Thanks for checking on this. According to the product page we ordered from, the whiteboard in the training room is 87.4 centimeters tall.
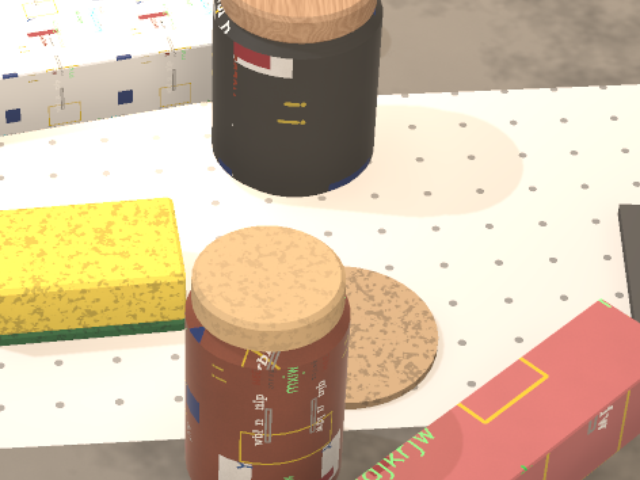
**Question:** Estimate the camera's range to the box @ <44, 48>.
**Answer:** 107.4 centimeters

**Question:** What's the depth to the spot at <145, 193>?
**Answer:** 105.1 centimeters

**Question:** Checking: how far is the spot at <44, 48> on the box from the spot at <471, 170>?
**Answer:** 21.9 centimeters

